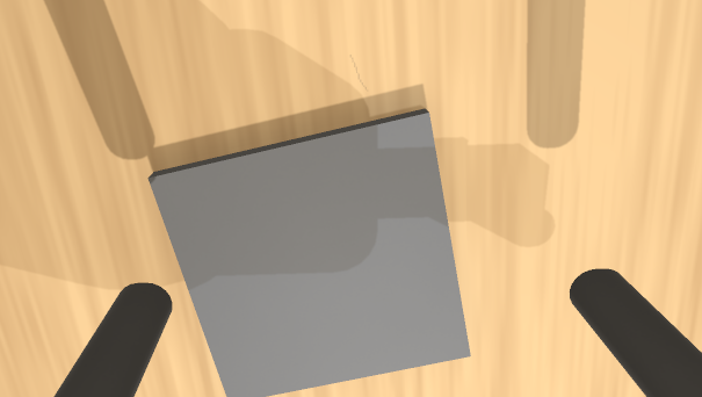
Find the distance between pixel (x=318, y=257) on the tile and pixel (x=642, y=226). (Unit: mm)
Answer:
About 88 millimetres
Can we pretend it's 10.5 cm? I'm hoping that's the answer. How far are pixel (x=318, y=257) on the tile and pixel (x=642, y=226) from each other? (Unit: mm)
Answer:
About 88 millimetres
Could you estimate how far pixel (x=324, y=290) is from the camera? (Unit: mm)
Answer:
About 156 millimetres
